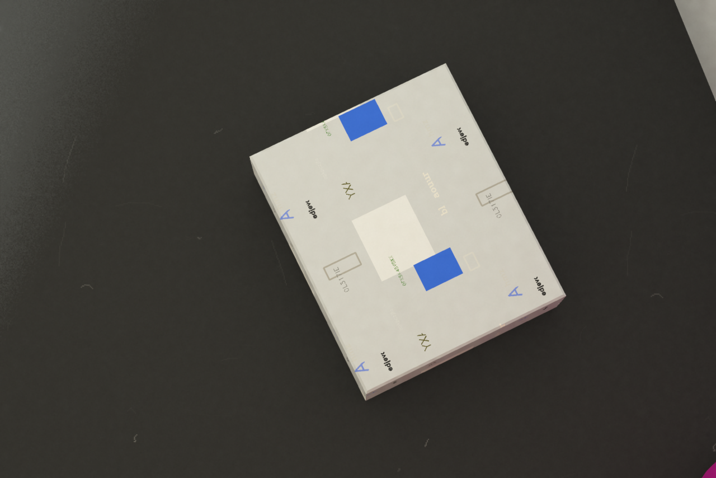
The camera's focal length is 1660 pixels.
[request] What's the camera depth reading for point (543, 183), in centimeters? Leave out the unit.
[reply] 56.5
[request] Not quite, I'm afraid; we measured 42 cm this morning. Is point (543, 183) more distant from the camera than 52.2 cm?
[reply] Nope.
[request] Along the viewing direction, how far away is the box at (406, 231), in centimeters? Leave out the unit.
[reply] 39.7
